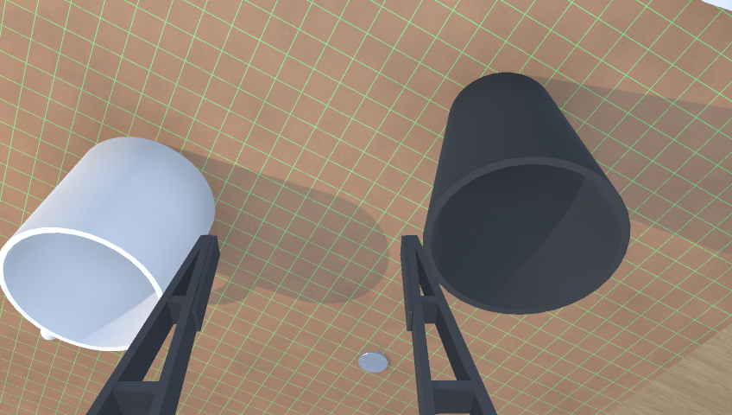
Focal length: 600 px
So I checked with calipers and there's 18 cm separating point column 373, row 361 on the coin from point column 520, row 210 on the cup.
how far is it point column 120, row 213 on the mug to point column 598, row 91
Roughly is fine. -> It comes to 23 cm.
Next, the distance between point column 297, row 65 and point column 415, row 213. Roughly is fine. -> 11 cm
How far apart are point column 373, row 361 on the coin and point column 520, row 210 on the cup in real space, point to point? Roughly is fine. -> 18 cm, going by the figure you gave.
